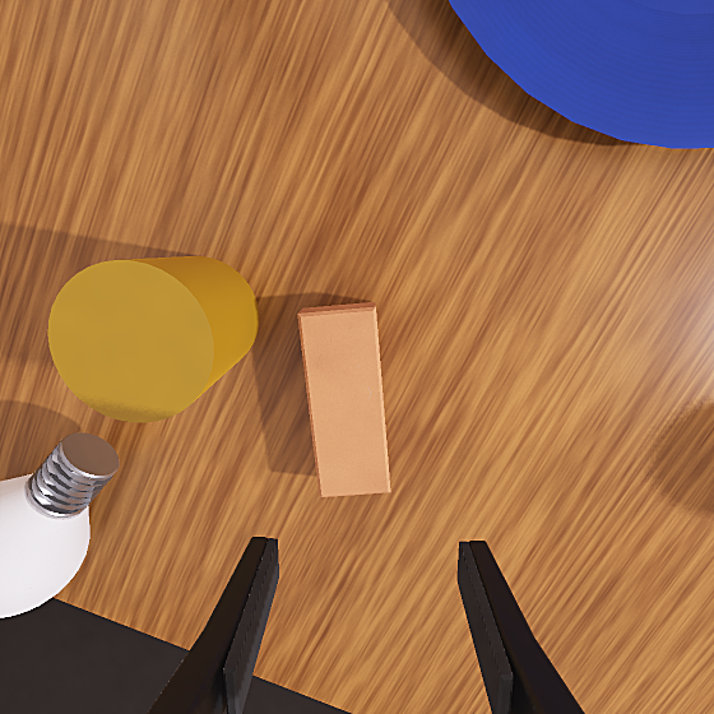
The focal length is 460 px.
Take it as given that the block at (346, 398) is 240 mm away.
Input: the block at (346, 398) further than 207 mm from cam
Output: Yes.
